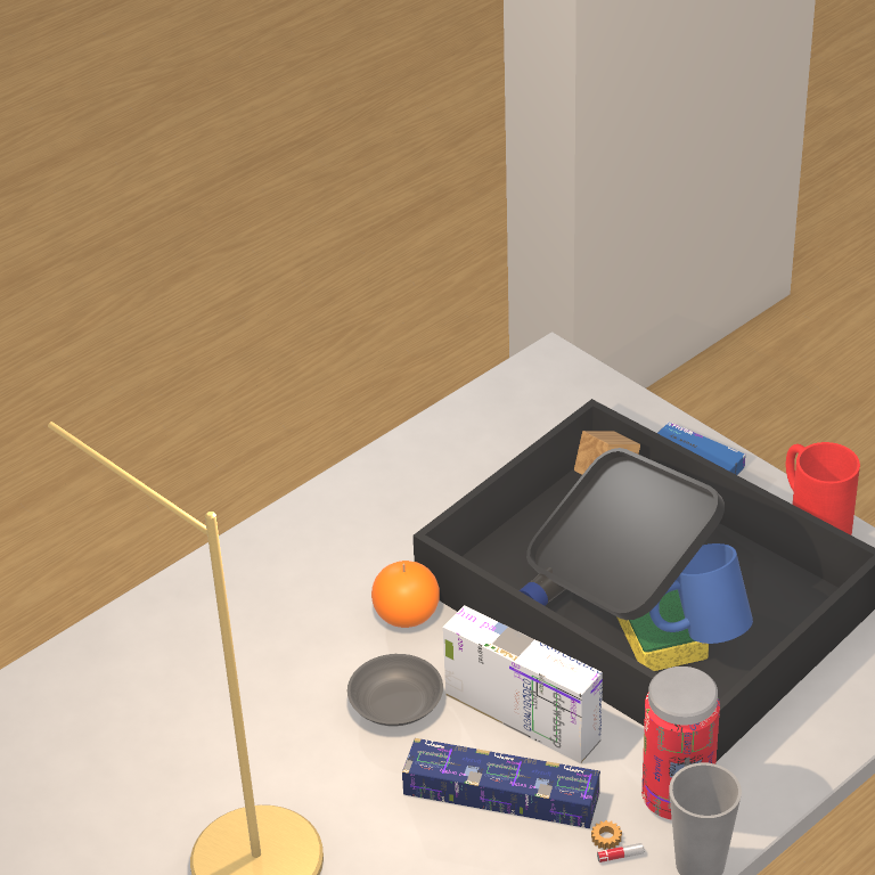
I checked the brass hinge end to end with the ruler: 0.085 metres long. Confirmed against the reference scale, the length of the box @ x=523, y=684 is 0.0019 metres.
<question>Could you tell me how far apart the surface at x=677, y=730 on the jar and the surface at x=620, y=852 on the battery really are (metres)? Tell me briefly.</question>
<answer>About 0.14 metres.</answer>
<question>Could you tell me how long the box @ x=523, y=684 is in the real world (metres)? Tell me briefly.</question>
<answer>I think there's been a mix-up: it looks like 0.18 metres, not 0.0019 metres.</answer>
